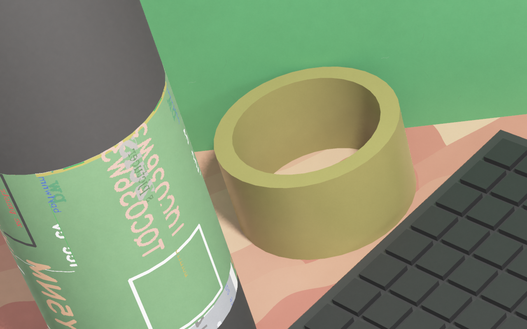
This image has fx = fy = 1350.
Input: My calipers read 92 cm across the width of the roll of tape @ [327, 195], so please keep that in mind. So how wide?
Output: 92 cm can't be right. It looks like about 92 millimeters.
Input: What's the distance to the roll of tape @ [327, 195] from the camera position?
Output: 643 millimeters.
